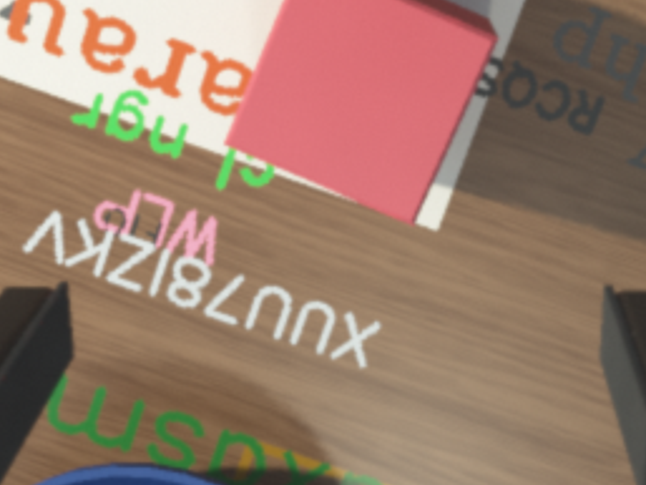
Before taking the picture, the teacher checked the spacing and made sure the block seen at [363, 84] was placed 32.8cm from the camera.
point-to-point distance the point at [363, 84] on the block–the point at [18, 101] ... 13.4cm
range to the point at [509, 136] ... 38.8cm
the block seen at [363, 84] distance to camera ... 32.8cm
